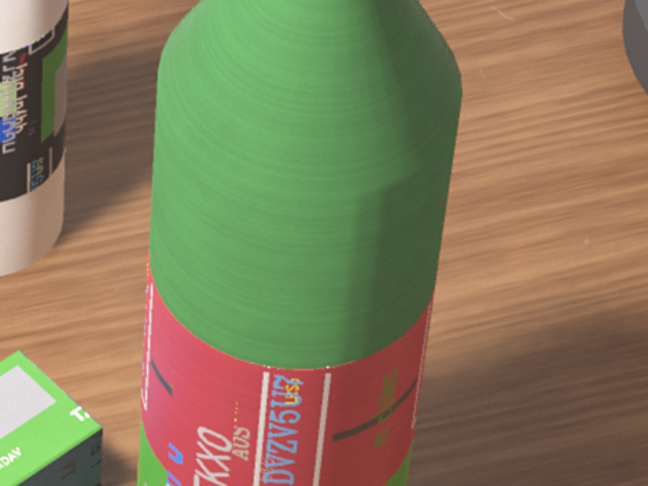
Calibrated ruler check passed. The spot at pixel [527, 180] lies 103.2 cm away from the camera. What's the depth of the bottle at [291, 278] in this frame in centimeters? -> 80.9
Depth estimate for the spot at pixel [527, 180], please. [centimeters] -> 103.2
